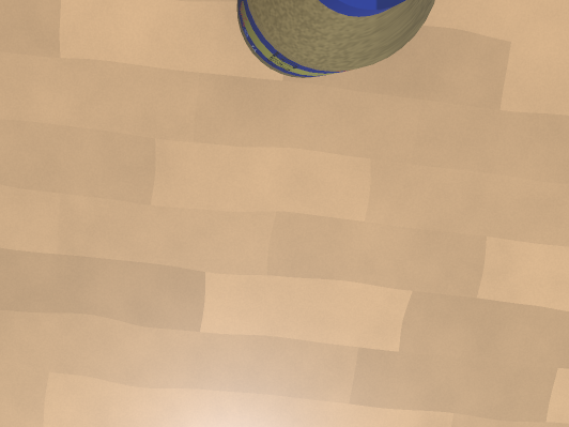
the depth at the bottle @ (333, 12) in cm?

16 cm.

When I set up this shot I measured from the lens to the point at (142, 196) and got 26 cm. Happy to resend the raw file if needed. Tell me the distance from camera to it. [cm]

26 cm.

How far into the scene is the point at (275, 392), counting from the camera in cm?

28 cm.

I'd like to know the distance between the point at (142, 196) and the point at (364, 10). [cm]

14 cm.

